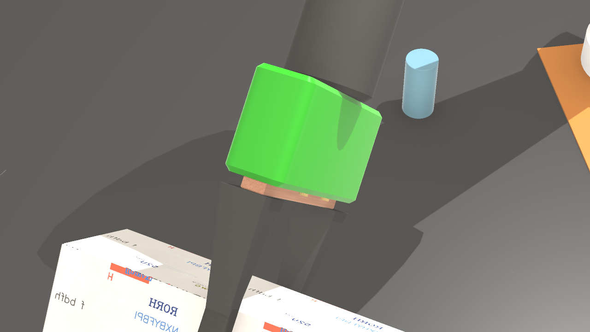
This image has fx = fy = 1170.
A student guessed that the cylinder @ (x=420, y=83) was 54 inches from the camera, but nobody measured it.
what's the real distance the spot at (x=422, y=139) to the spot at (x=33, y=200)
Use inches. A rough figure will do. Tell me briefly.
Looks like 12 inches.

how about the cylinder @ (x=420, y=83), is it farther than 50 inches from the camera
Nope.

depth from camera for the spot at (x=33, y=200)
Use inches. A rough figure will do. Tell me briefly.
The camera is 35 inches from the spot at (x=33, y=200).

